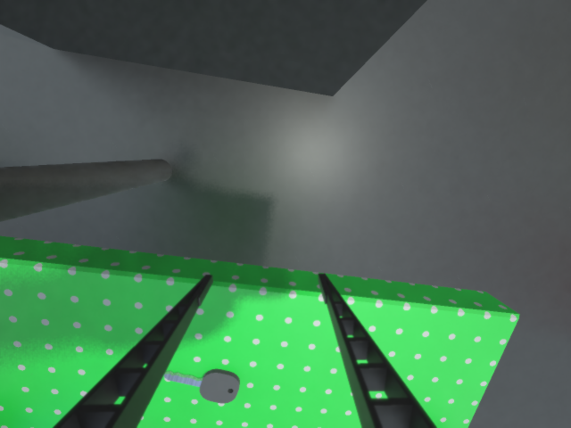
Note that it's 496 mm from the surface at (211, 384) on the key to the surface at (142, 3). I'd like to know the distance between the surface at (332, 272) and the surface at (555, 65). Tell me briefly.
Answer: 928 mm
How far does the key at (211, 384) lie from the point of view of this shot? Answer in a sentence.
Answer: The camera is 119 mm from the key at (211, 384).
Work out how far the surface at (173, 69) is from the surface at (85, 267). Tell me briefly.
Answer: 743 mm
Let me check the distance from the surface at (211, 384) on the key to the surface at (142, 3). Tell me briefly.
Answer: 496 mm
